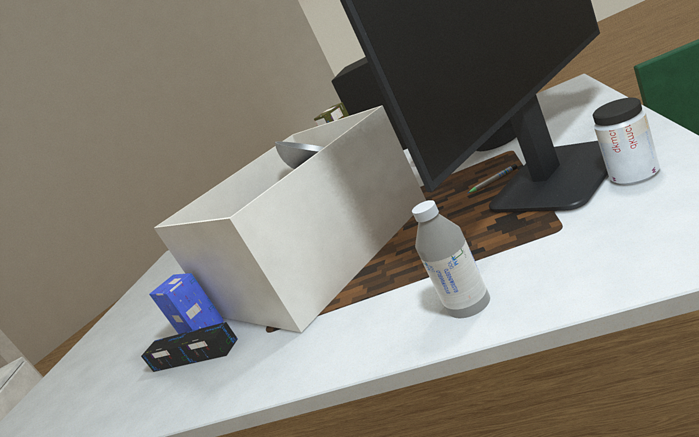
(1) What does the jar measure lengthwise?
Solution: 12.3 cm.
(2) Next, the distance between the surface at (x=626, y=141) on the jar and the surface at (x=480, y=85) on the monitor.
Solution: 21.8 cm.
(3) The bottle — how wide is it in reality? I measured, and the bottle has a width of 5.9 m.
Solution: That 5.9 m doesn't fit this picture. I'd estimate 5.9 cm.
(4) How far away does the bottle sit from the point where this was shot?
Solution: 59 cm.
